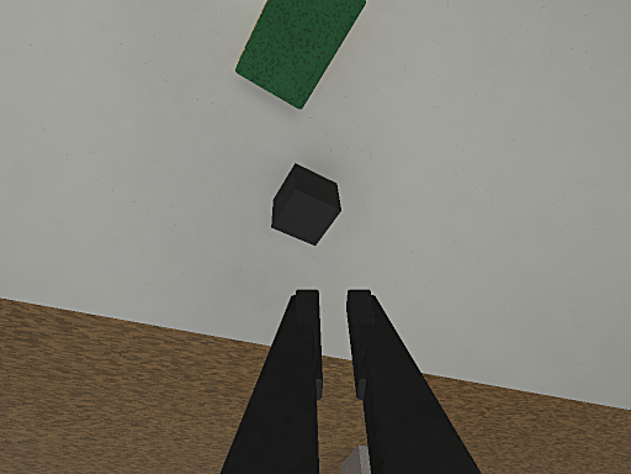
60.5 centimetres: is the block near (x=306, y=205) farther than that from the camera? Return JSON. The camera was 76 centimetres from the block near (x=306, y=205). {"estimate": true}
